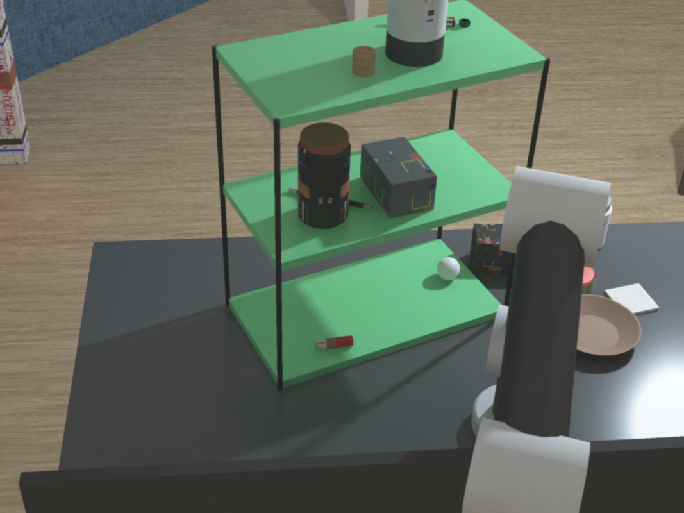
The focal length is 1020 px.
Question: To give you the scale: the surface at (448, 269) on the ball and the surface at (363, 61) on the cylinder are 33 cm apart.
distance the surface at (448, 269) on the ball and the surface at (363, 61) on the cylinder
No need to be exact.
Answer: 33 cm

